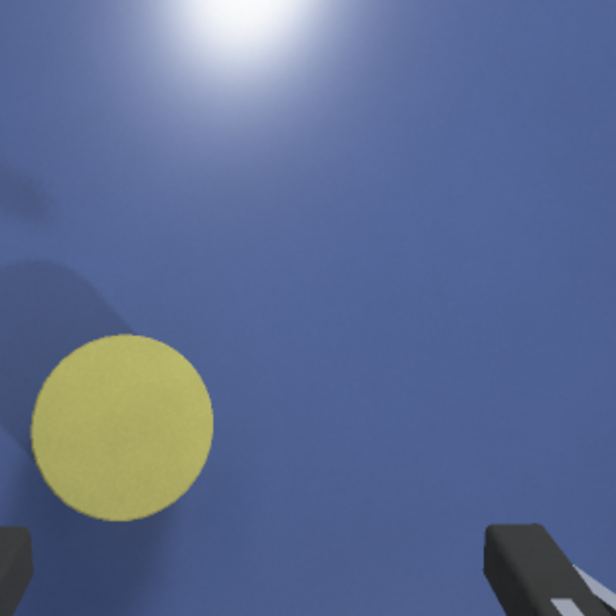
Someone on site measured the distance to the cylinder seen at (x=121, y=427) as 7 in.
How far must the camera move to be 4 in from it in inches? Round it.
3
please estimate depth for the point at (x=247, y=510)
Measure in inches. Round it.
9
